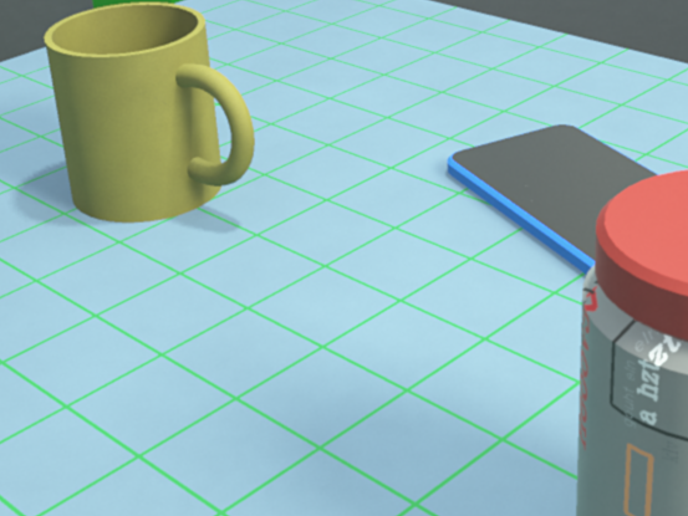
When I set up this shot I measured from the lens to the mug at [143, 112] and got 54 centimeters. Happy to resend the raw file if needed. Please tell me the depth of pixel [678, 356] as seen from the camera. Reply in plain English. The camera is 28.5 centimeters from pixel [678, 356].
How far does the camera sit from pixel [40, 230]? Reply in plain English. The camera is 56.3 centimeters from pixel [40, 230].
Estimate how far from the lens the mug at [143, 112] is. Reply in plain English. The camera is 54 centimeters from the mug at [143, 112].
